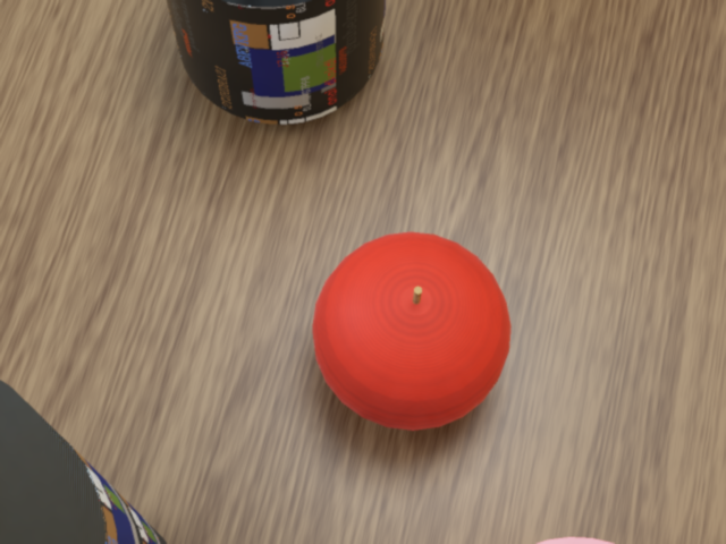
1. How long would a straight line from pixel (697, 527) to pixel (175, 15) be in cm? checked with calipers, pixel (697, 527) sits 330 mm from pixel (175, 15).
33 cm.
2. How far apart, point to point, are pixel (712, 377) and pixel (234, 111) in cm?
Roughly 26.3 cm.
